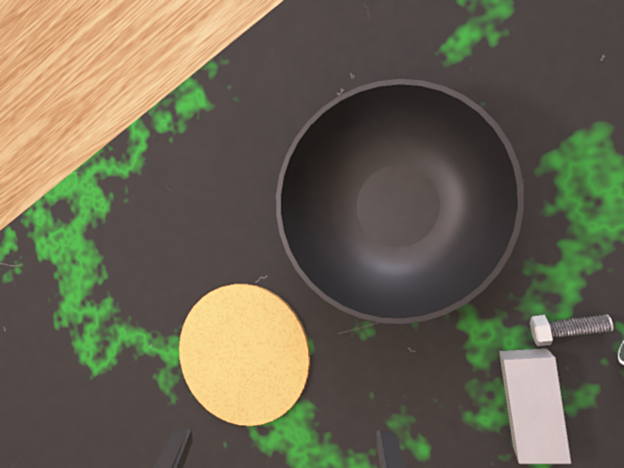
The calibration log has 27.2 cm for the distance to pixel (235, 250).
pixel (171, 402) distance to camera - 28.5 cm
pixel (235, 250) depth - 27.2 cm
